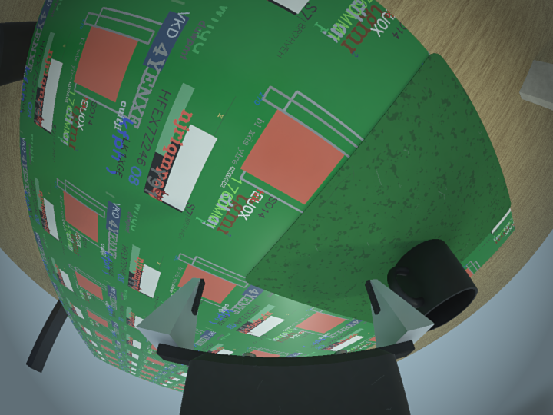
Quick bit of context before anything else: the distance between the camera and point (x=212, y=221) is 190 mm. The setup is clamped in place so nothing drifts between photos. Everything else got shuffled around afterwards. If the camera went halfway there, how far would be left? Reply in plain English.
That would be 95 mm.
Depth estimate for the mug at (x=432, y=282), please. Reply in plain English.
Measured from the camera, the mug at (x=432, y=282) is 167 mm away.
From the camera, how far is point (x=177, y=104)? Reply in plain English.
The range from the camera to point (x=177, y=104) is 135 mm.
